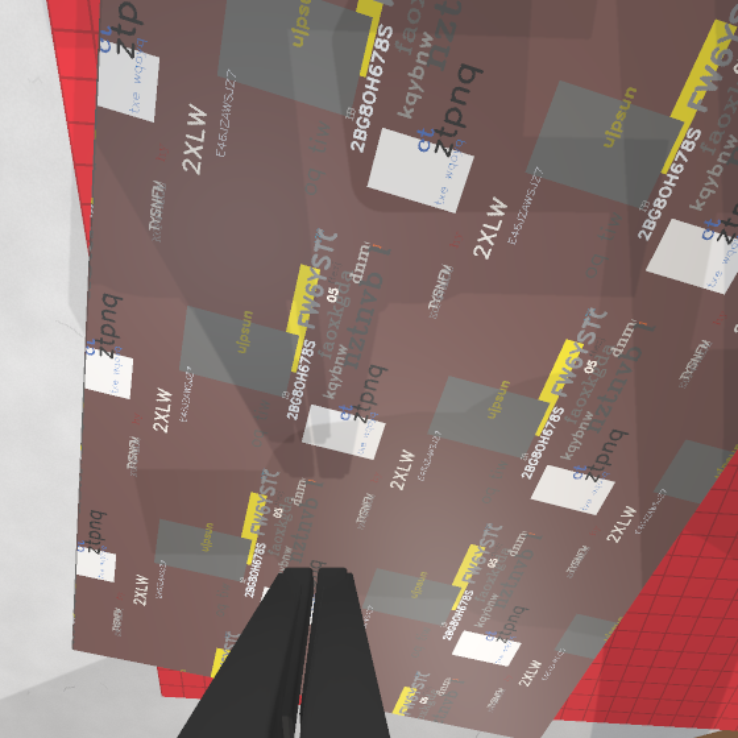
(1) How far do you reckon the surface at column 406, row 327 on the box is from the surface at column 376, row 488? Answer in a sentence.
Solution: The segment joining the surface at column 406, row 327 on the box and the surface at column 376, row 488 has a length of 1.5 in.
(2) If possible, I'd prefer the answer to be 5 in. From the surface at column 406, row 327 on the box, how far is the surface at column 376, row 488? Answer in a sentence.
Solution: The segment joining the surface at column 406, row 327 on the box and the surface at column 376, row 488 has a length of 1.5 in.
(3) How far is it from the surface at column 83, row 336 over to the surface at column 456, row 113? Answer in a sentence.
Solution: A string stretched from the surface at column 83, row 336 to the surface at column 456, row 113 would measure 5.9 in.
